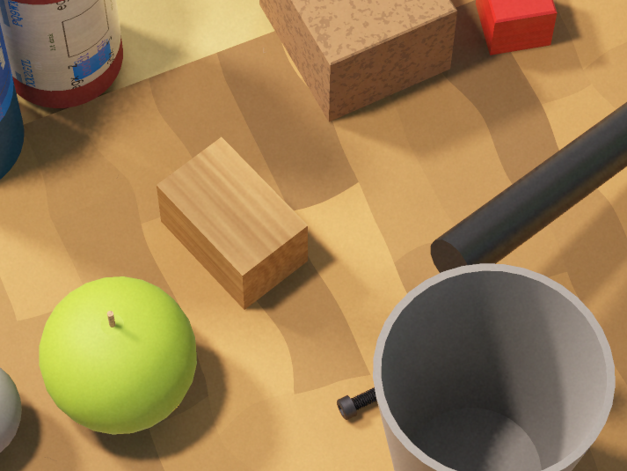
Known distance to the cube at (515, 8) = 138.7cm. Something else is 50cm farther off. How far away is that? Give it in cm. Going by the figure you gave, it's 188.7cm.
